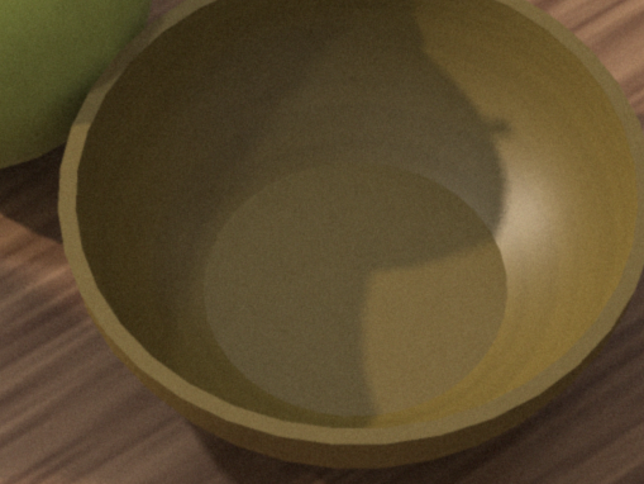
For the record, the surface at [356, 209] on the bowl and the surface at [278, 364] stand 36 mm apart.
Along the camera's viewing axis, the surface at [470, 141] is 546 mm out.
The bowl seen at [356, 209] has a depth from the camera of 544 mm.
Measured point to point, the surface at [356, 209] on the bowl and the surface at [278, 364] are 36 mm apart.
